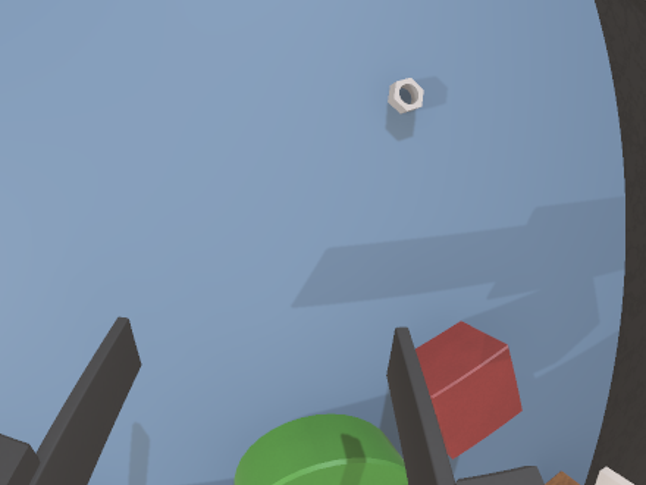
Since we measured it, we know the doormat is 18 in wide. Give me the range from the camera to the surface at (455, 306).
approximately 5.2 in

